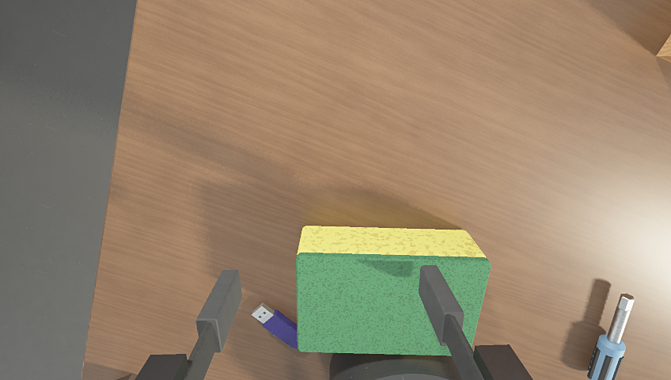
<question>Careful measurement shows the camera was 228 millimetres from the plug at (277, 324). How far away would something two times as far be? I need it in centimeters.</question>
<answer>45.6 cm</answer>
